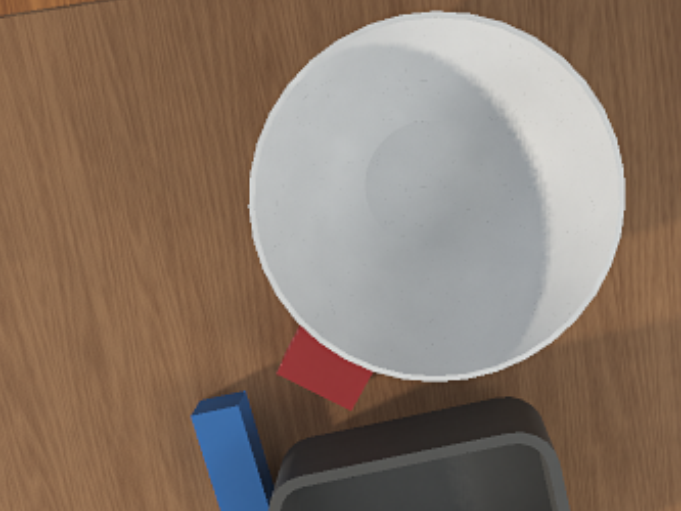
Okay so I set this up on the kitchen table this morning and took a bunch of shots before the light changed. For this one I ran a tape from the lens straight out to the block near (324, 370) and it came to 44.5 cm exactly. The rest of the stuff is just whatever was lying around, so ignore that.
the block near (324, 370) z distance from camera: 44.5 cm
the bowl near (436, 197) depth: 44.5 cm
